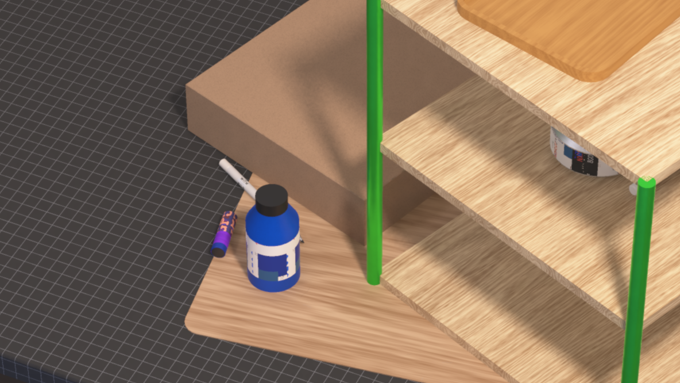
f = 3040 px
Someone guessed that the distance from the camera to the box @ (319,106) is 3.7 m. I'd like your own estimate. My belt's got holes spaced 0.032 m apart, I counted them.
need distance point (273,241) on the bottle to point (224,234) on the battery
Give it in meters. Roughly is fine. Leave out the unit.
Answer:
0.1
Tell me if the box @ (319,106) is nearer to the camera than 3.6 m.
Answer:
Yep
